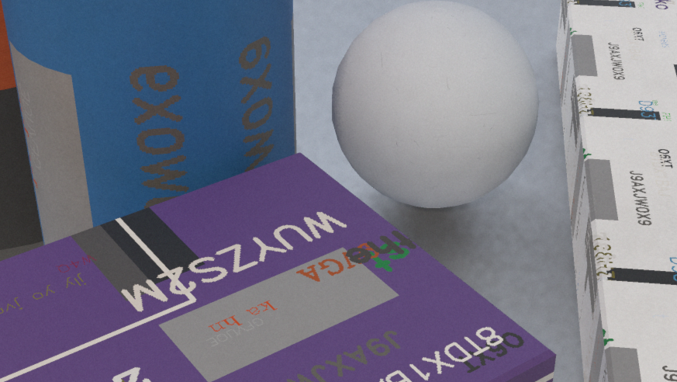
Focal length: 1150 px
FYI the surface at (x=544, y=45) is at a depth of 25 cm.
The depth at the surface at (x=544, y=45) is 25 cm.
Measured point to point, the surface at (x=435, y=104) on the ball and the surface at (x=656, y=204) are 4 cm apart.
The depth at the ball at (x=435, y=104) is 18 cm.
